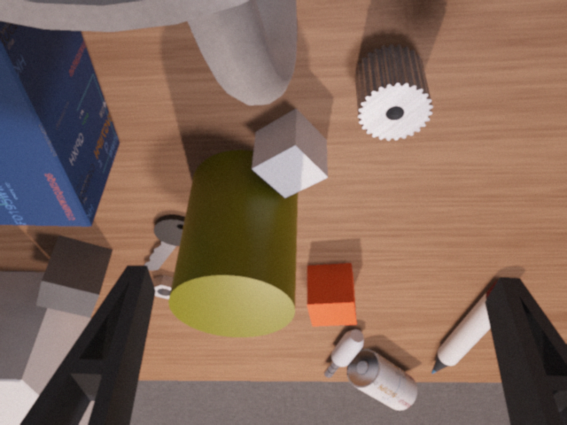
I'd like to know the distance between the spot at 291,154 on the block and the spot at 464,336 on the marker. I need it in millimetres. 183
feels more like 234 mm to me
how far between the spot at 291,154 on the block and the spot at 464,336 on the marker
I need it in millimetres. 183
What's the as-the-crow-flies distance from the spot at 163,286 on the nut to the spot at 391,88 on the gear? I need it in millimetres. 175
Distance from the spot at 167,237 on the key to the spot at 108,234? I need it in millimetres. 31
